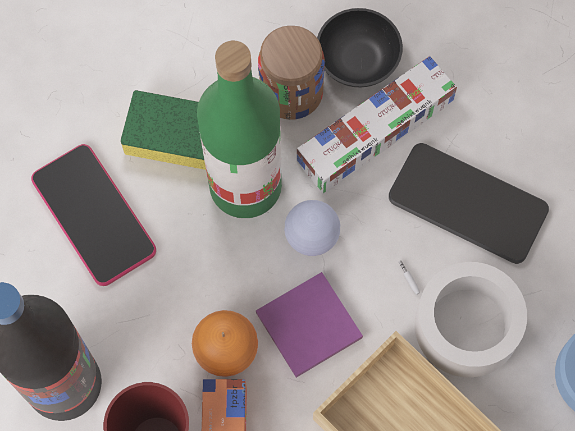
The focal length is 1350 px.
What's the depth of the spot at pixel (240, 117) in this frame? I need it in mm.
1188 mm.
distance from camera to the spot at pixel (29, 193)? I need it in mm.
1403 mm.
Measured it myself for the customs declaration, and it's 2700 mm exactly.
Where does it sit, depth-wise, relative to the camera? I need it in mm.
2700 mm.
